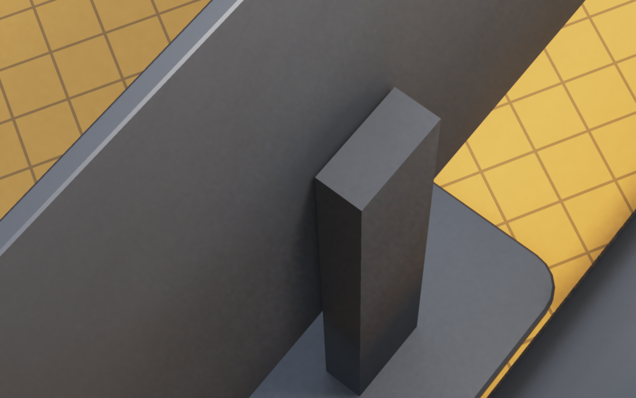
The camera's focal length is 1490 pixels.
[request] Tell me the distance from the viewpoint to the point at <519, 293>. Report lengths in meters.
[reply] 0.892 m
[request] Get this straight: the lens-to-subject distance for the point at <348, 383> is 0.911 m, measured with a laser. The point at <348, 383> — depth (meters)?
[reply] 0.911 m
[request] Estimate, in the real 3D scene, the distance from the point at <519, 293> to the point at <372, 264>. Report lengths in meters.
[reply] 0.232 m
